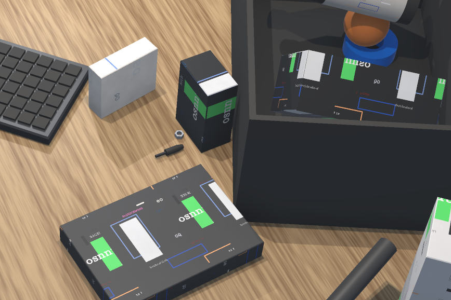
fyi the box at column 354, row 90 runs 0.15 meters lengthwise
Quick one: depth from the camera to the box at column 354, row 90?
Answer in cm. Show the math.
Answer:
True size = 15.0 cm (given)
Edge pixels: (277, 78), (439, 110)
Apparent size = sqrt((439 - 277)**2 + (110 - 78)**2) = 165 px
Focal length ~ 1150 px
Distance from the camera = focal length * true size / apparent size = 1150 * 15.0 / 165 = 104.5 cm
